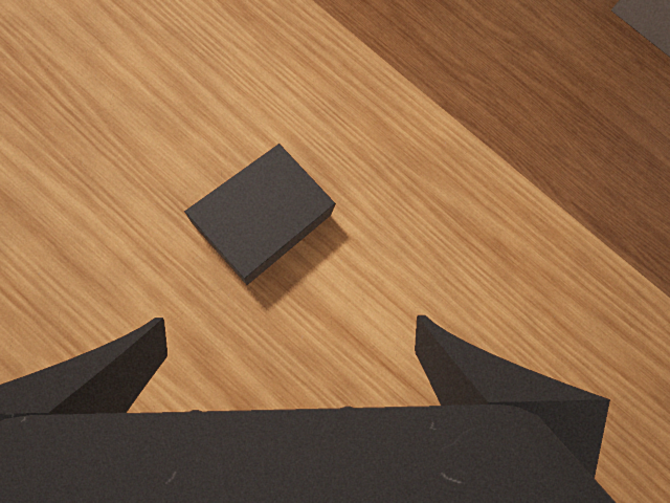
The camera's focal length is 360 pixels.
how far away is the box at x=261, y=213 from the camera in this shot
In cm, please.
I'd say 26.8 centimeters.
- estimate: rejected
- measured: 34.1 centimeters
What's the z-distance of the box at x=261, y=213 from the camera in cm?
34.1 centimeters from the camera.
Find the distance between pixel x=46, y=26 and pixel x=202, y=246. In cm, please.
It comes to 30.1 centimeters.
